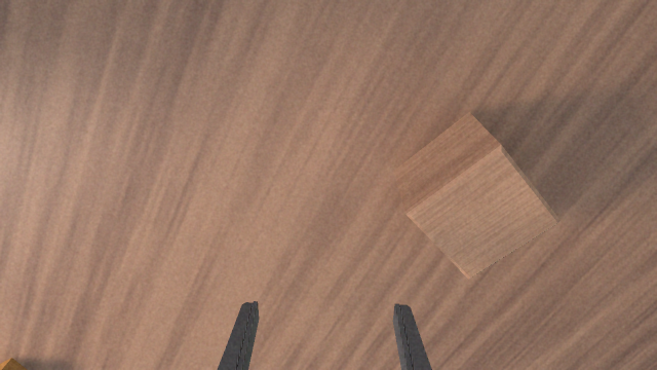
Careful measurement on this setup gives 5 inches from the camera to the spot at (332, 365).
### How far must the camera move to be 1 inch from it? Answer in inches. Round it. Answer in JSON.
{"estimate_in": 4}

